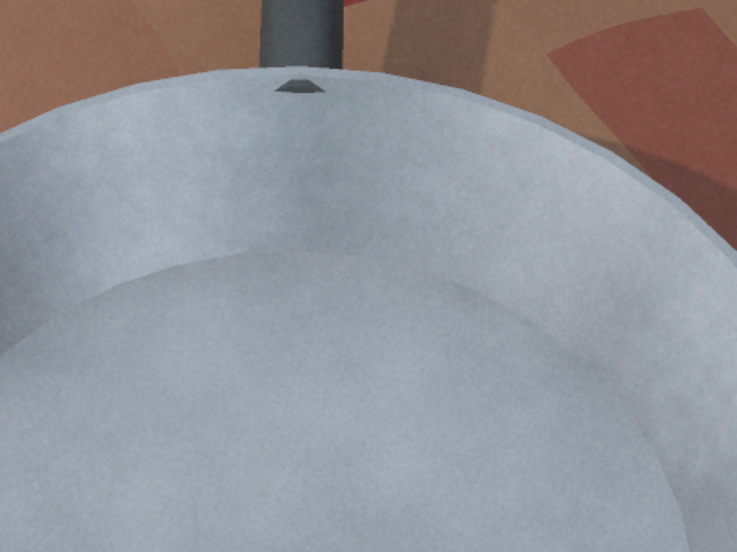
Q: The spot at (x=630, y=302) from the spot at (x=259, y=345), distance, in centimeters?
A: 9.3
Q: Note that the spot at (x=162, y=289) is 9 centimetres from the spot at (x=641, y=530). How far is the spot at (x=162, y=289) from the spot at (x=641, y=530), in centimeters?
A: 9
